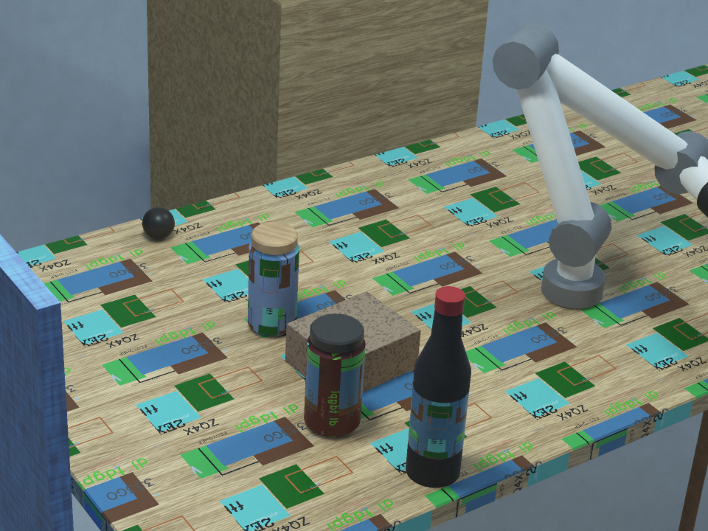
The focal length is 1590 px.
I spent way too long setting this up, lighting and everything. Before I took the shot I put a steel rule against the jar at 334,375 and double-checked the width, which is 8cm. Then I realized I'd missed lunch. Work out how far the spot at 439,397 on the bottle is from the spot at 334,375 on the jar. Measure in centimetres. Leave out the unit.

18

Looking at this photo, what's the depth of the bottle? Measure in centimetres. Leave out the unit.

213

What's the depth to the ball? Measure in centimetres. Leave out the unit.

267

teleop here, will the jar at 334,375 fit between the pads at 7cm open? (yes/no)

No.

